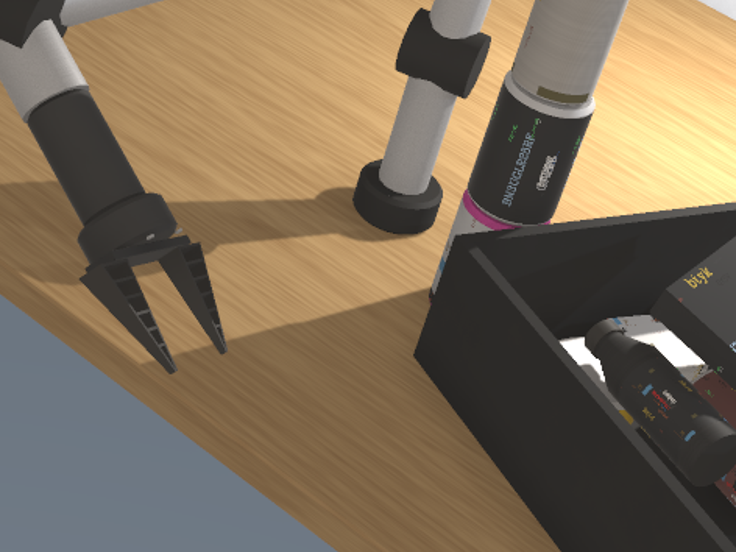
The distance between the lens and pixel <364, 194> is 134.1cm.
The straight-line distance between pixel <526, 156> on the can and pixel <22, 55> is 40.6cm.
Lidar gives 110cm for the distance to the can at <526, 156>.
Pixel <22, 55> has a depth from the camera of 87.4cm.
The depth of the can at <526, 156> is 110cm.
